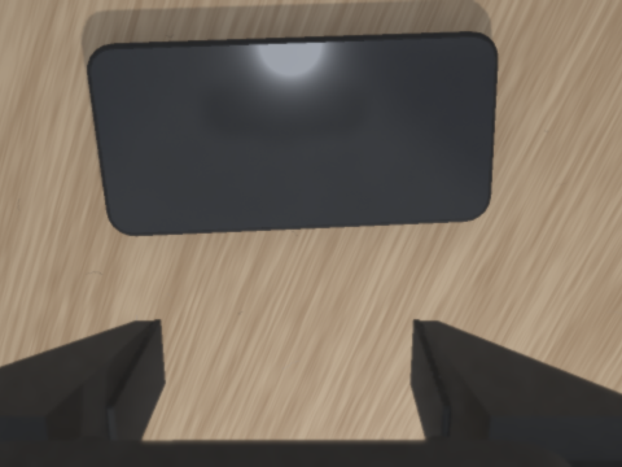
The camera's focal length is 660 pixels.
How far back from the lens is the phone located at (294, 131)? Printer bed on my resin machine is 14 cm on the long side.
23.9 cm
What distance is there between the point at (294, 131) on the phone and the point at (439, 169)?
5.6 cm
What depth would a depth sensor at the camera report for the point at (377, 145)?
24.2 cm
